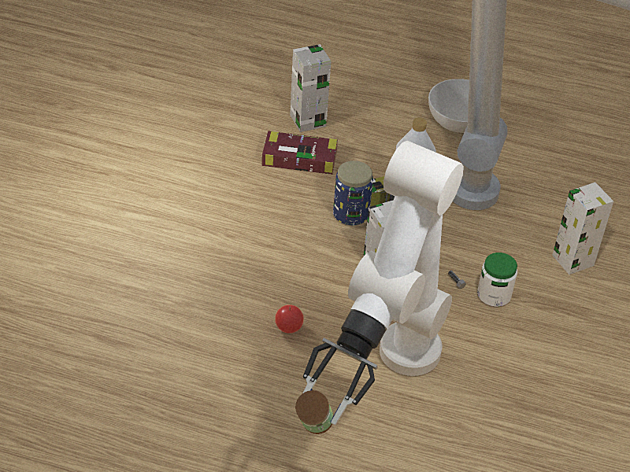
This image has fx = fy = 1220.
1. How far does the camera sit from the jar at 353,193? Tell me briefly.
The depth is 2.8m.
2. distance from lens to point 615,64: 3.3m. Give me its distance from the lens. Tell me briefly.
3.3m from the camera.
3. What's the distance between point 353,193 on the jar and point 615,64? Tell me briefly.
It comes to 1m.
